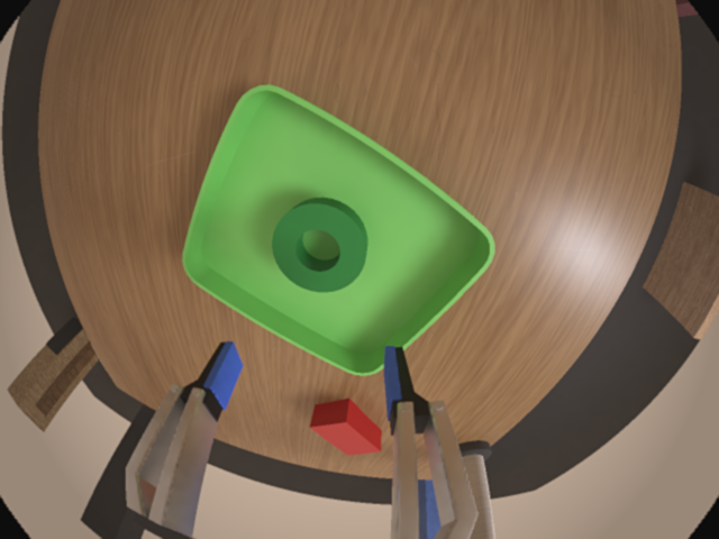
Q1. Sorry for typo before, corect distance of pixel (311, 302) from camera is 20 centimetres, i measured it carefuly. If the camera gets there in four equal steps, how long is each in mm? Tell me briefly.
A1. That comes to 50 mm.

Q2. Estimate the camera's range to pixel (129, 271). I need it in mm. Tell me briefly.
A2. That's 209 mm.

